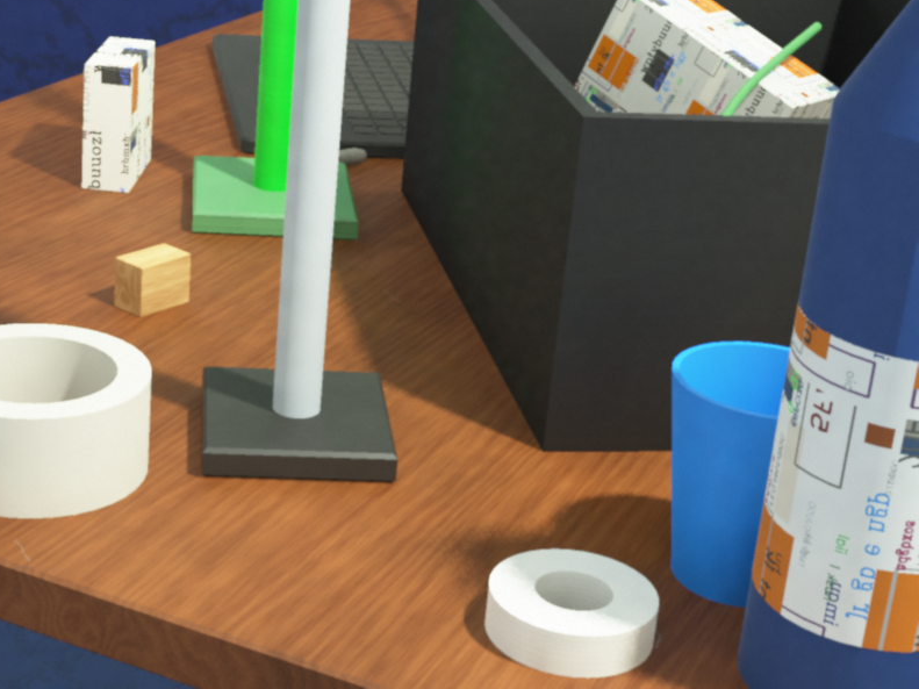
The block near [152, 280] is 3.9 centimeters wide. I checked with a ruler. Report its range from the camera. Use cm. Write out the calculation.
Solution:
Actual size = 3.9 cm (from the question)
Edge pixels: (116, 279), (189, 281)
Size in pixels = √((189 - 116)² + (281 - 279)²) = 73 px
Focal length ≈ 1910 px
Depth = focal length × actual size / size in pixels = 1910 × 3.9 / 73 = 102.0 cm
